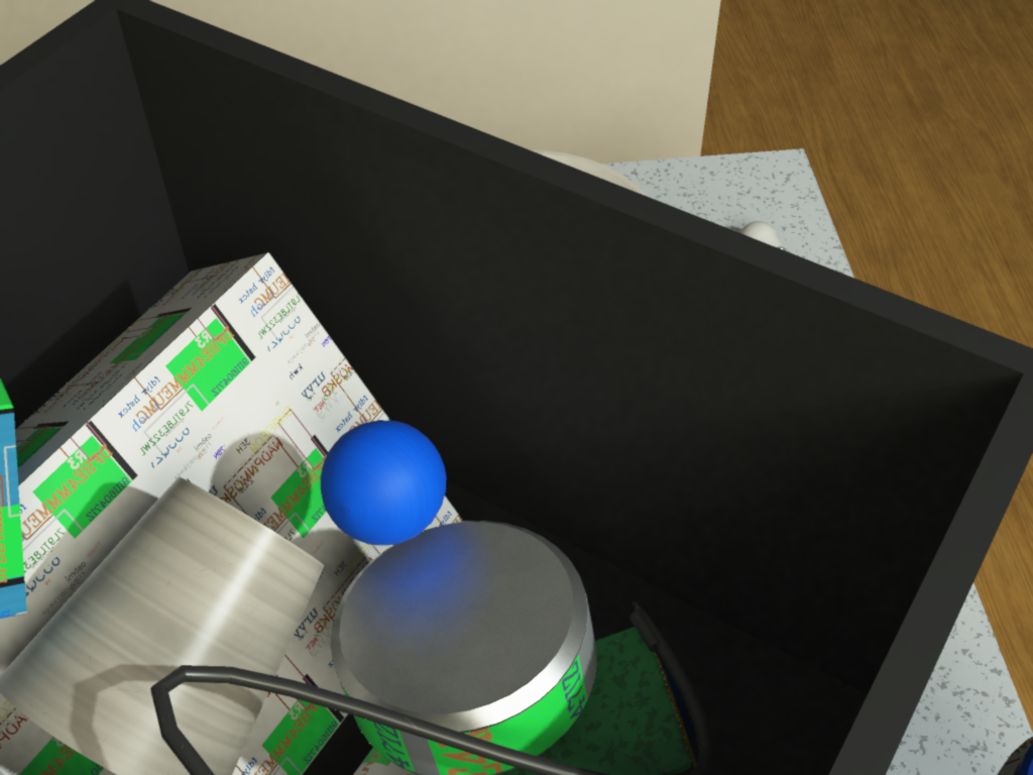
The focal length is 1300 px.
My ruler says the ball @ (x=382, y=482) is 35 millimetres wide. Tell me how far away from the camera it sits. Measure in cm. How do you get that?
Physical span ≈ 3.5 cm (given)
Edge pixels: (320, 482), (445, 482)
Apparent span = 445 − 320 = 125 px
Depth = focal length × physical span / apparent span = 1300 × 3.5 / 125 = 36.4 cm
